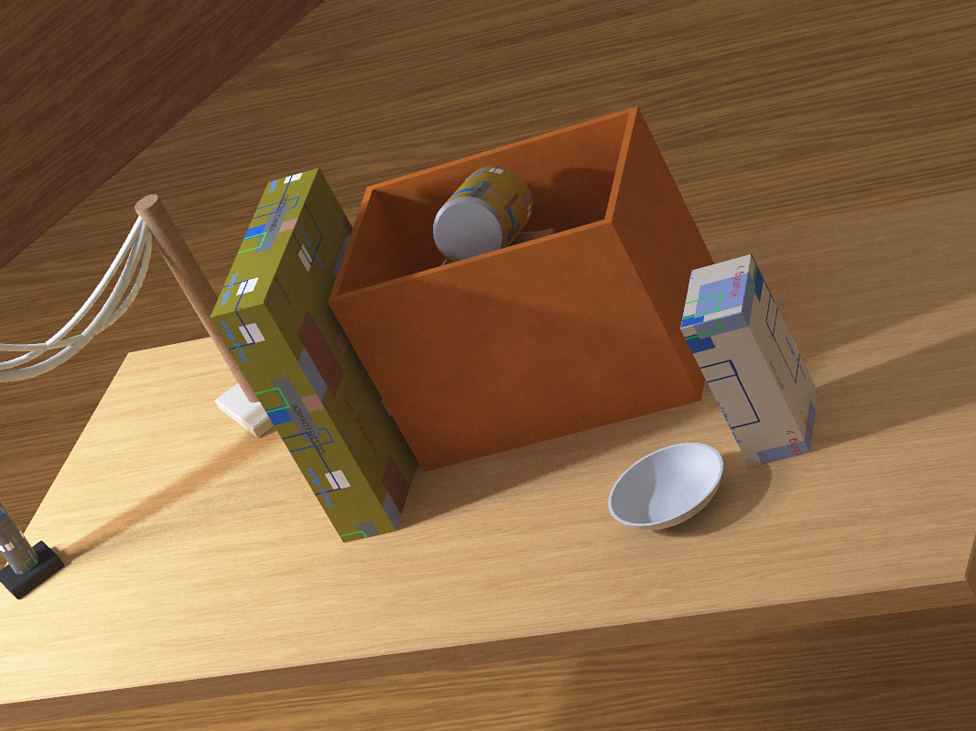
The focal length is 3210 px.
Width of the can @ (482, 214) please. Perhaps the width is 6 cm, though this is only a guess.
Looks like 7 cm.
